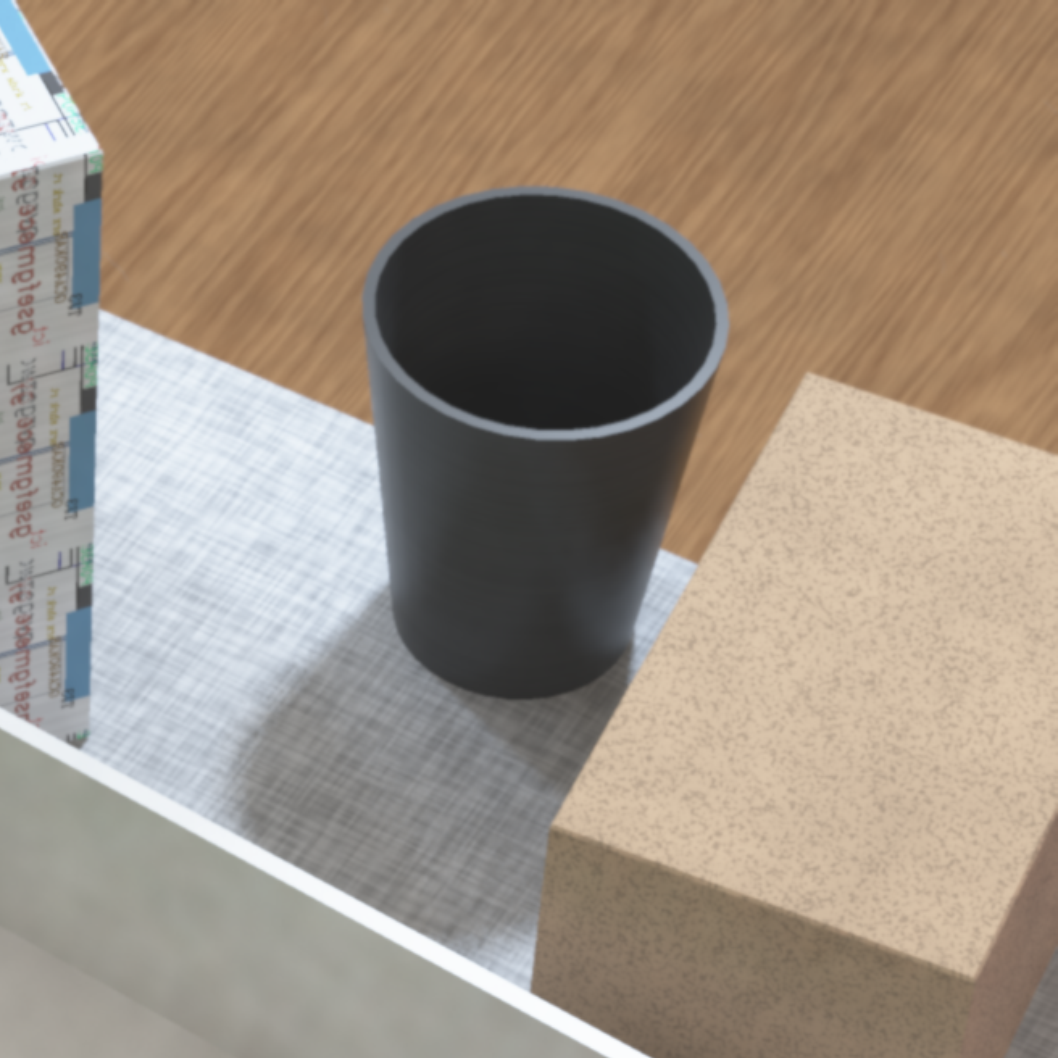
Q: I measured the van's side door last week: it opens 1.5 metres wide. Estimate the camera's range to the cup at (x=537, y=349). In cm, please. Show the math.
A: Physical size ≈ 8.0 cm
Edge pixels: (370, 389), (677, 489)
Size in the image = √((677 - 370)² + (489 - 389)²) = 323 px
Focal length ≈ 5440 px
Depth = focal length · physical size / size in the image = 5440 · 8.0 / 323 = 134.7 cm
